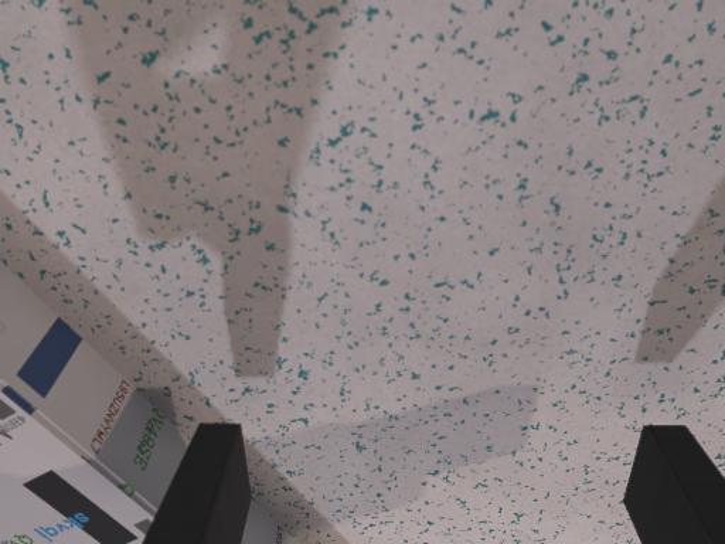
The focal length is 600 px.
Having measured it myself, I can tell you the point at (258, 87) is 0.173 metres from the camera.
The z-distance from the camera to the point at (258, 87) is 0.173 metres.
